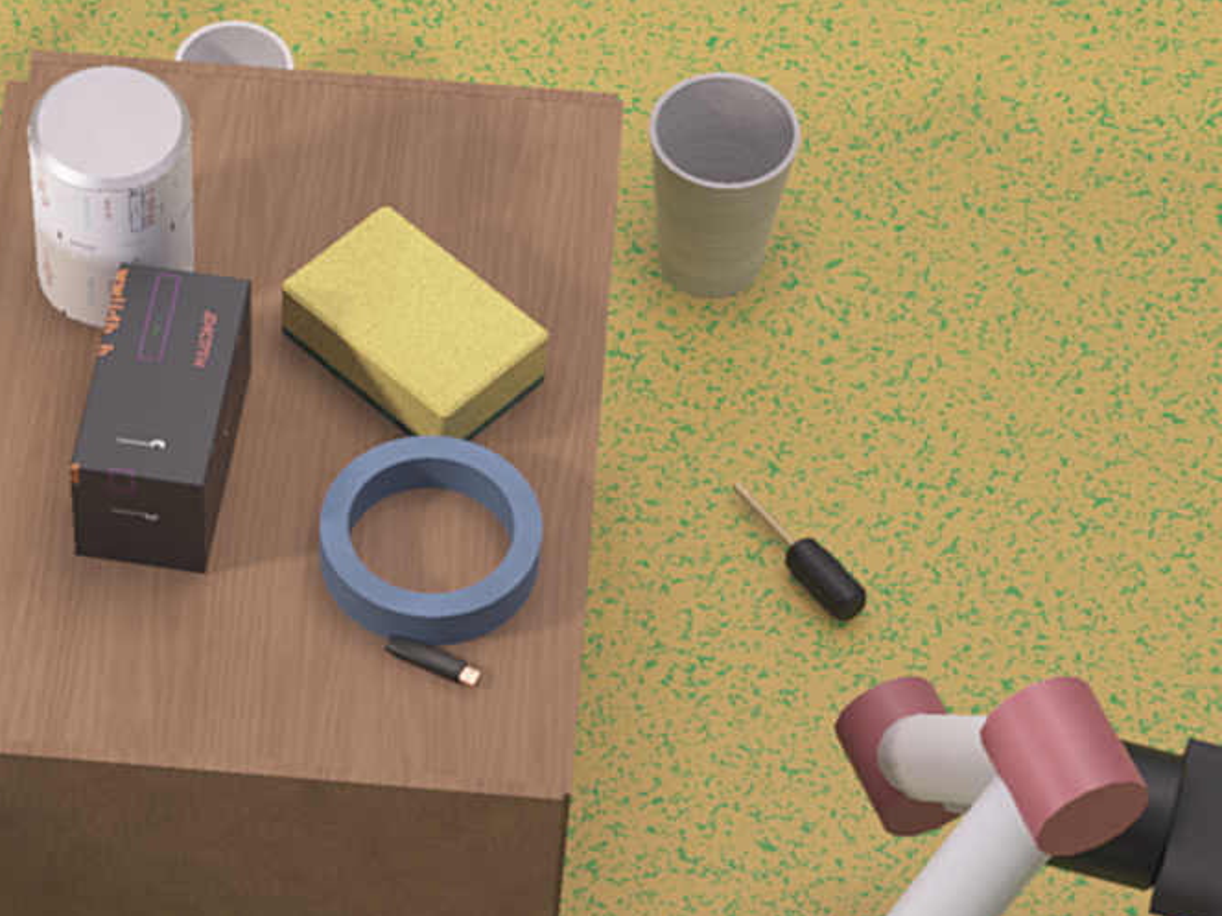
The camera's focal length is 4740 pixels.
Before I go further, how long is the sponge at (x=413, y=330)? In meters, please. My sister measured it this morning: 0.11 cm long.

Roughly 0.11 metres. The 0.11 cm figure must have the wrong number or unit.

